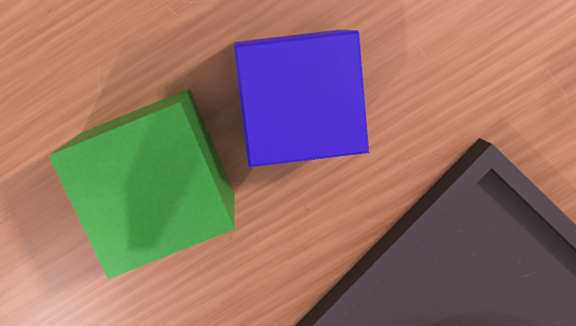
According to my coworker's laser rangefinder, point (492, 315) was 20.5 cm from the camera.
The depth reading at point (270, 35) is 18.4 cm.
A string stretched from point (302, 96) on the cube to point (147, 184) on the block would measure 4.4 cm.
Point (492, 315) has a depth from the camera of 20.5 cm.
